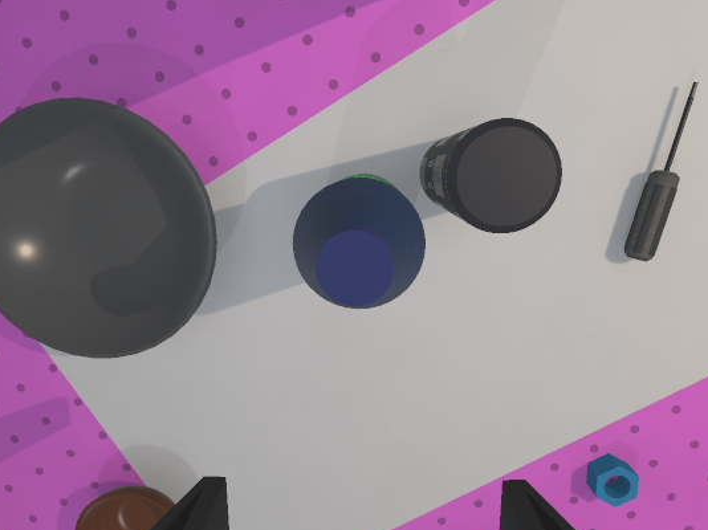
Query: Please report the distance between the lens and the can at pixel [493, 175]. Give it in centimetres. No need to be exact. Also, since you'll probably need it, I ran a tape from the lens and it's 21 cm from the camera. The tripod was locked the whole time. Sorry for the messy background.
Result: 21 cm
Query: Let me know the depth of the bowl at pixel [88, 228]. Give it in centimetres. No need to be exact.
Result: approx. 36 cm
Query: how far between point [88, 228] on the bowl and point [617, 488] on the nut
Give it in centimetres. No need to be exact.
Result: approx. 47 cm
